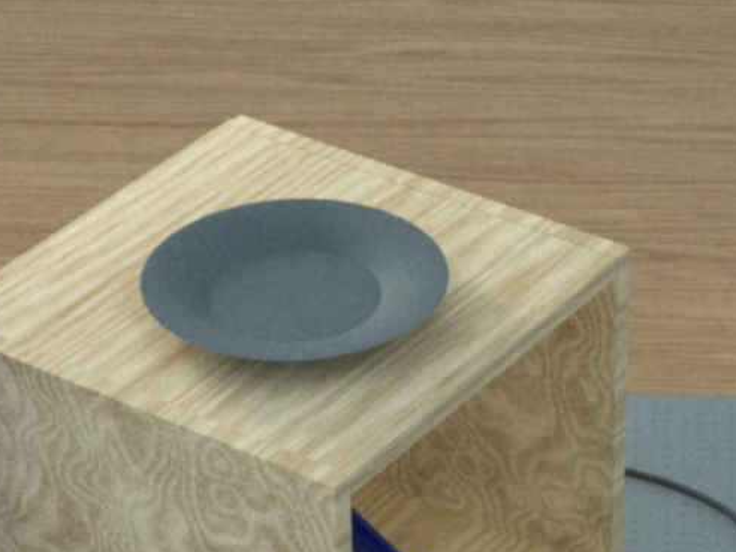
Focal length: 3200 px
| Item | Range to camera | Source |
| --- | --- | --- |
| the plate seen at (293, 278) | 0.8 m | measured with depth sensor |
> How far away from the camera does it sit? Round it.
0.8 m
